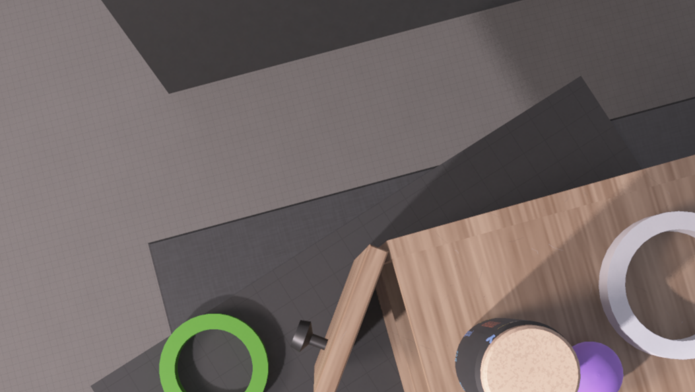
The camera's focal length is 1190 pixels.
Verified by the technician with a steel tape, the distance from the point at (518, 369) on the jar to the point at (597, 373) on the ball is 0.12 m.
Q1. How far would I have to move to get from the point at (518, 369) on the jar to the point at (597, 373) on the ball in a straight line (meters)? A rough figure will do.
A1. 0.12 m.

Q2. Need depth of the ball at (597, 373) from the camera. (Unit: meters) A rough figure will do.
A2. ~0.87 m.

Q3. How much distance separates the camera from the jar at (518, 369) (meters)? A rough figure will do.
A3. ~0.77 m.

